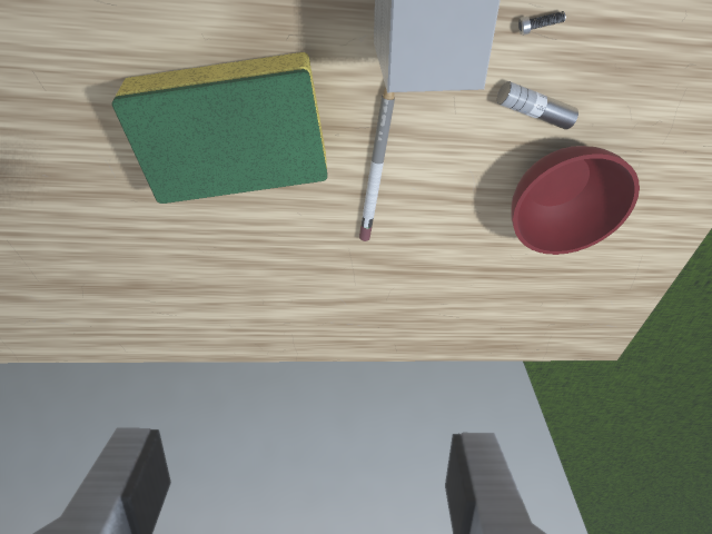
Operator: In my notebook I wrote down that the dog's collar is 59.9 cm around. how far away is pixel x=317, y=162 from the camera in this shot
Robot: 31.3 cm
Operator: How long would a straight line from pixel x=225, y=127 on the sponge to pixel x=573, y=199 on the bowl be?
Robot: 24.6 cm
